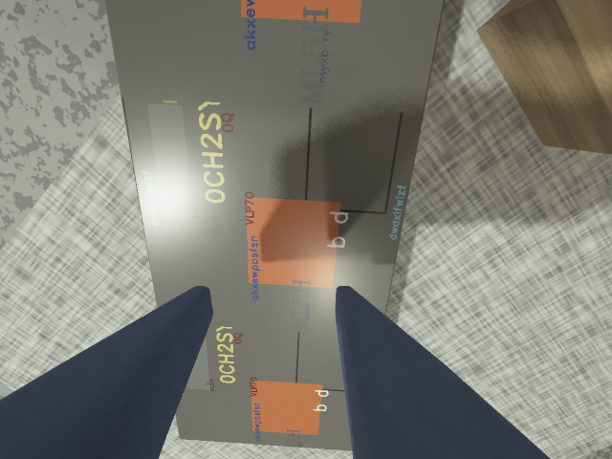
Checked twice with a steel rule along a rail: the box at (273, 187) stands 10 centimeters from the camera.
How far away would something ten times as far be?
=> It works out to 100 centimeters.
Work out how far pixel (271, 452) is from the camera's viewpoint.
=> The camera is 19.3 centimeters from pixel (271, 452).
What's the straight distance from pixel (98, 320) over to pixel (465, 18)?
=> Straight line: 21.7 centimeters.
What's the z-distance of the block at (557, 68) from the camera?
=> The depth is 8.4 centimeters.
